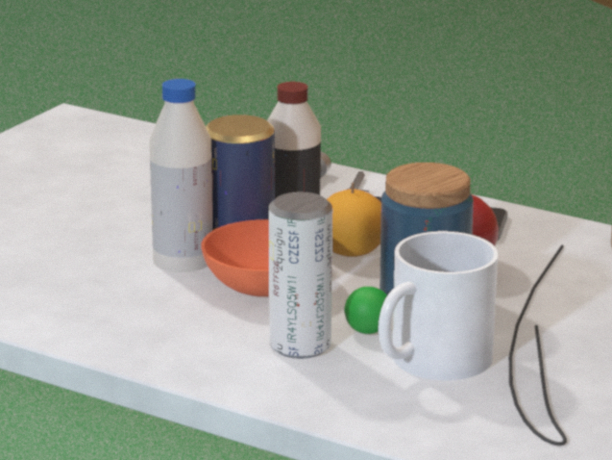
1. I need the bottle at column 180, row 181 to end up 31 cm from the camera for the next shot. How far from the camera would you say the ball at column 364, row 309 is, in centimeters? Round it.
It's 165 cm away.
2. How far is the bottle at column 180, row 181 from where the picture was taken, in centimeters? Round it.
I'd say 176 cm.
